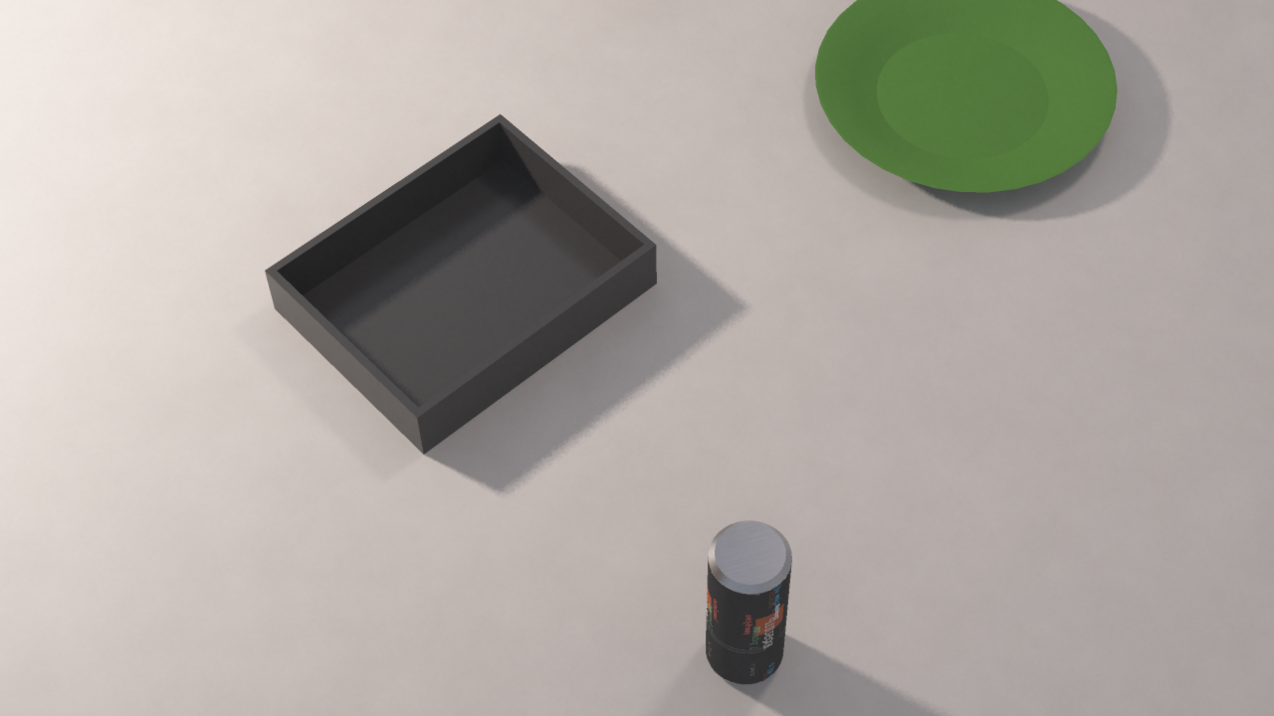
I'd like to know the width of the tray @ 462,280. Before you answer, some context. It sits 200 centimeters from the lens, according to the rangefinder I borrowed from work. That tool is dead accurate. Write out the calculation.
Distance from the camera: about 200.0 cm (as stated)
Edges: (336, 368), (584, 185)
Size in the image = sqrt((584 - 336)^2 + (368 - 185)^2) = 308 px
Focal length: about 2040 px
Actual size = distance from the camera * size in the image / focal length = 200.0 * 308 / 2040 = 30.2 cm
